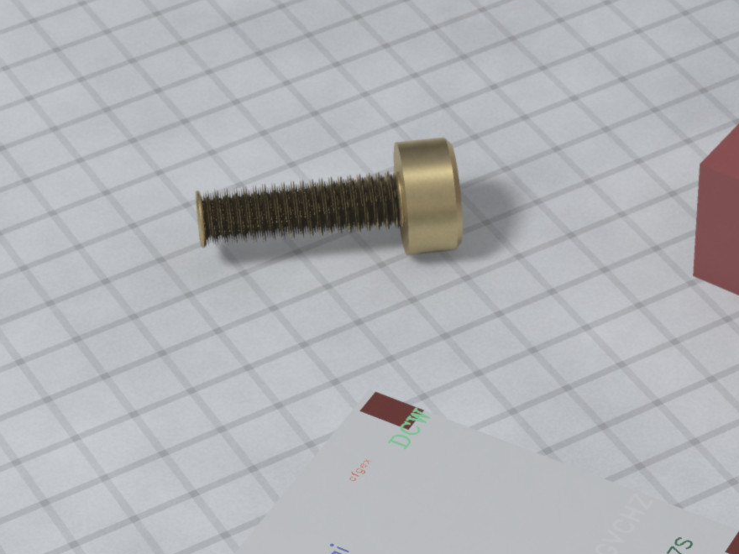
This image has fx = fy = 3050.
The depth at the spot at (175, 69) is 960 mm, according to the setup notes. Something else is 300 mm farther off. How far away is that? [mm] 1260 mm.
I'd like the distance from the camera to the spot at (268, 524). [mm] Roughly 776 mm.
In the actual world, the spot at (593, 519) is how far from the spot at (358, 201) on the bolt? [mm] Roughly 146 mm.
